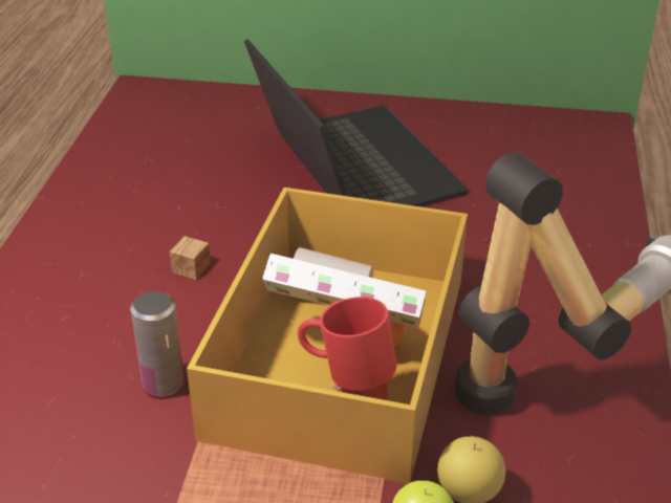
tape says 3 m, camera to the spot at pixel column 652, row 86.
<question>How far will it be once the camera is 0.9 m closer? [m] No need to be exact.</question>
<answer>2.1 m</answer>
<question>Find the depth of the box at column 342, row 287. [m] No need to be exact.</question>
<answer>approximately 1 m</answer>
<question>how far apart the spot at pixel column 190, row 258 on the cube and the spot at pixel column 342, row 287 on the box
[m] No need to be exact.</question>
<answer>approximately 0.2 m</answer>
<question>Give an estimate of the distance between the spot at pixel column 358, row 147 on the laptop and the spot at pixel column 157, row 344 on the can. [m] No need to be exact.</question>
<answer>approximately 0.5 m</answer>
